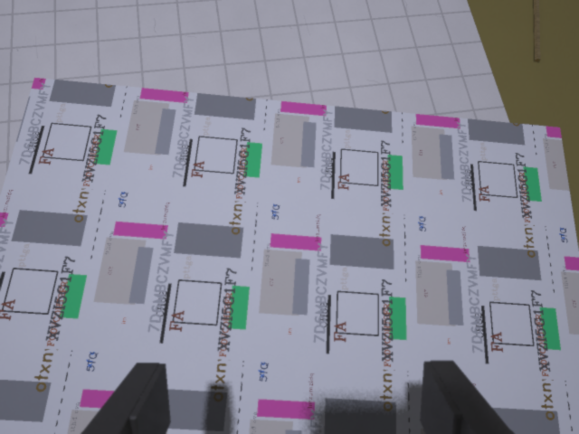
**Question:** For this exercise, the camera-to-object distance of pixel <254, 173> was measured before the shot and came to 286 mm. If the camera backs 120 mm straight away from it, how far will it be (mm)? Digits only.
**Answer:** 406

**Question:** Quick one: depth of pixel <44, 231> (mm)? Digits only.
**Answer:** 264

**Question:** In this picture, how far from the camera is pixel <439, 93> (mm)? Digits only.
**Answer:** 317

